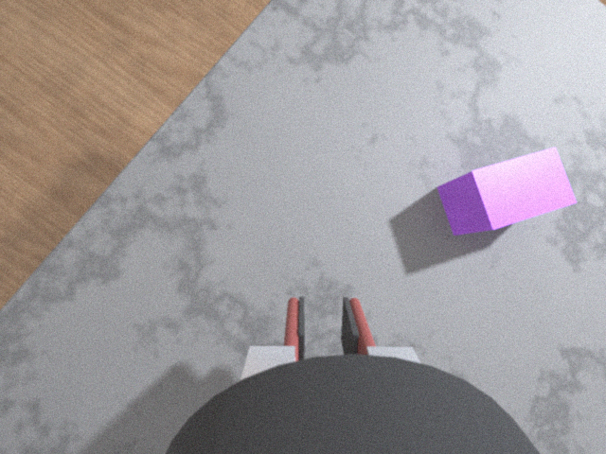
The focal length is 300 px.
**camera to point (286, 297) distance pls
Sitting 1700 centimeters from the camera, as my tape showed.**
That 1700 centimeters doesn't fit this picture. I'd estimate 18.5 centimeters.

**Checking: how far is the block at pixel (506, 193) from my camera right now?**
I'd say 17.2 centimeters.

